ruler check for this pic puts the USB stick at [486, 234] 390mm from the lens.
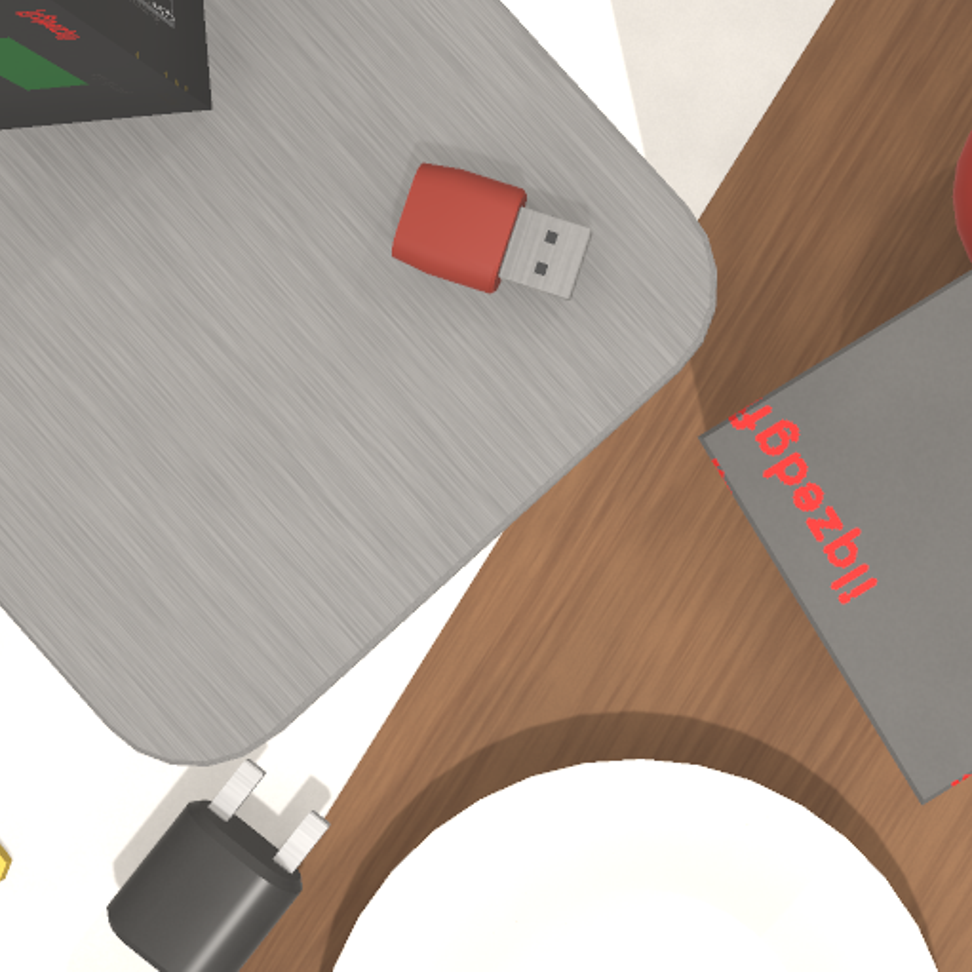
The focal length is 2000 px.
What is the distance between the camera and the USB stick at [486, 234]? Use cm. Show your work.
Depth ≈ 39.0 cm, as given
So the depth is 39.0 cm.
